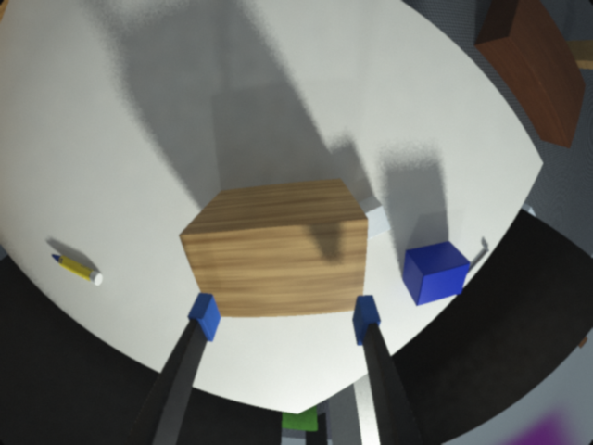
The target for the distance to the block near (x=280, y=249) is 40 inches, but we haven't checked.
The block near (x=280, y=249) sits 4.2 inches from the camera.
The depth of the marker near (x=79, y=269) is 7.7 inches.
